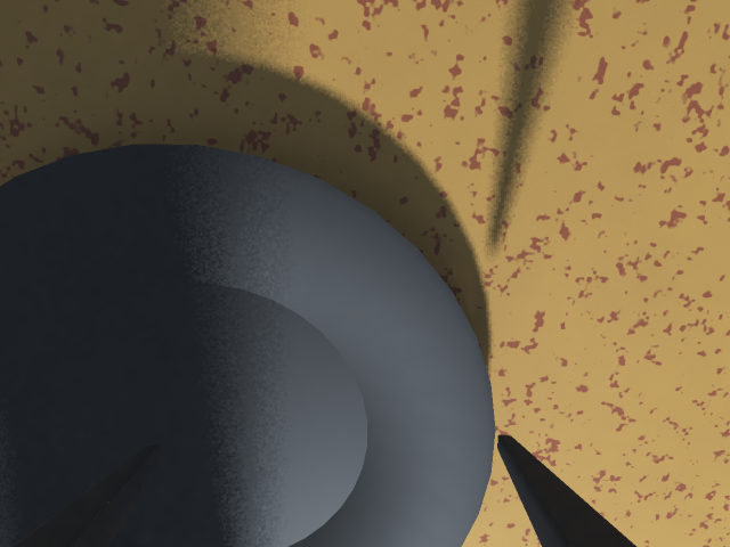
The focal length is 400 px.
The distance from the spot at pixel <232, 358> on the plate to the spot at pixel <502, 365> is 96mm.
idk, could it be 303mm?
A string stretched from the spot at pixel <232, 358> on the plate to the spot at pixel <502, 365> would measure 96mm.
